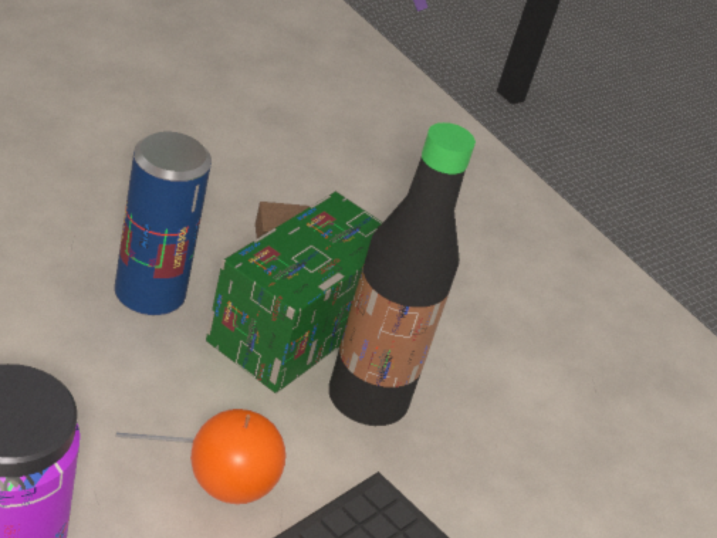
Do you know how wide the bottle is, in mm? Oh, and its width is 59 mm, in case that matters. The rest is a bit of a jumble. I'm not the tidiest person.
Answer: 59 mm wide.
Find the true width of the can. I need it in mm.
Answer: 52 mm
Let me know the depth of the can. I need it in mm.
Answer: The camera is 964 mm from the can.
